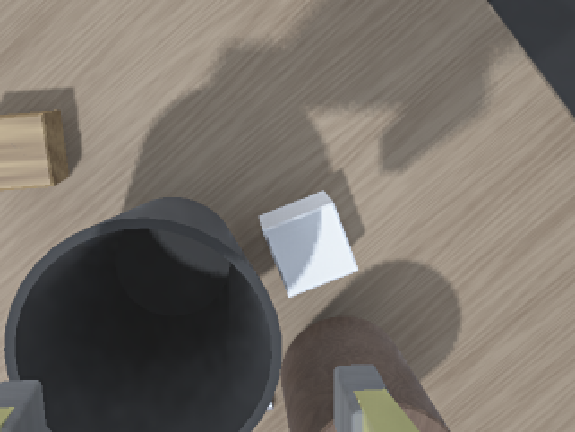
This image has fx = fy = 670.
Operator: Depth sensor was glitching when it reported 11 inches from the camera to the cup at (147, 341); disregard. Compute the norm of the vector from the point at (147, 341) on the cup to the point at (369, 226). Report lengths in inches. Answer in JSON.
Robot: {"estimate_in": 4.1}
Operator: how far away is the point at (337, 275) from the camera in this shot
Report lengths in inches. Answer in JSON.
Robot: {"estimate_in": 10.4}
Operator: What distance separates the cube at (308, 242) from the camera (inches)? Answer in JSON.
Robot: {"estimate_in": 10.2}
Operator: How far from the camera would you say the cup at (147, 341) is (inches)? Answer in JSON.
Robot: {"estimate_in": 10.4}
